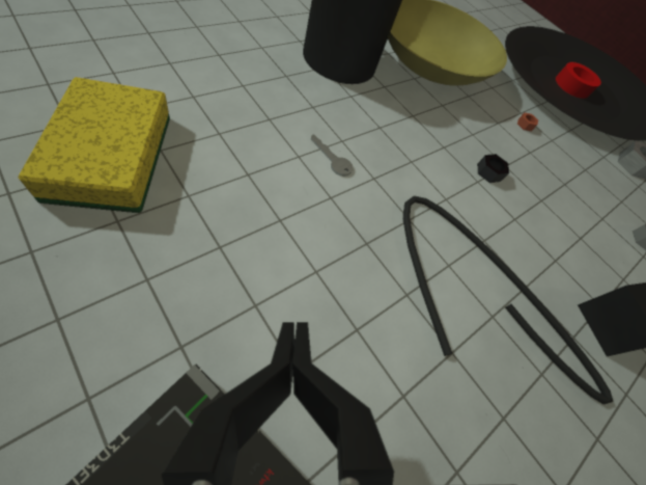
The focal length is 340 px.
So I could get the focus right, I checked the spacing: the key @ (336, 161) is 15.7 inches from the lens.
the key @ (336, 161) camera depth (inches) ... 15.7
